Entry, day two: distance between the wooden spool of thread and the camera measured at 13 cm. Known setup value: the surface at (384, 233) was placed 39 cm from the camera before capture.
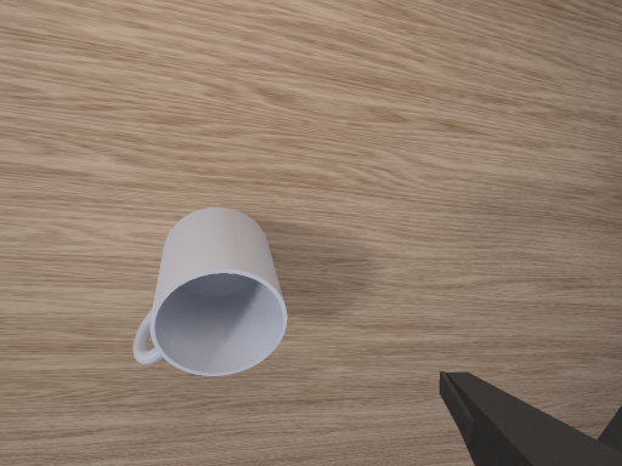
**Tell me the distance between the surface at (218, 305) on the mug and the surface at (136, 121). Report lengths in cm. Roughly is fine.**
About 17 cm

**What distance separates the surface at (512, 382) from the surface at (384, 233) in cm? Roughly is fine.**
About 32 cm

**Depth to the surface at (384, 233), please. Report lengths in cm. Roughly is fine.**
39 cm

